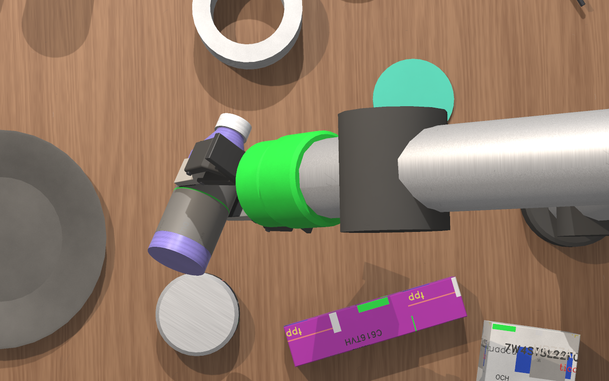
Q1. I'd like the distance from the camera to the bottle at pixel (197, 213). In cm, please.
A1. About 105.3 cm.

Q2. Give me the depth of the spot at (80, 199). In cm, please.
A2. 131.8 cm.

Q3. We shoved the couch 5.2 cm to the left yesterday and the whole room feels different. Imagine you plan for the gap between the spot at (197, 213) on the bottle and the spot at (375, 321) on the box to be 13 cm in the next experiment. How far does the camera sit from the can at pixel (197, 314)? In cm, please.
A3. Somewhere near 129 cm.

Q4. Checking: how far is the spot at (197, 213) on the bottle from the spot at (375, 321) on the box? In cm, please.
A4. ~30.8 cm

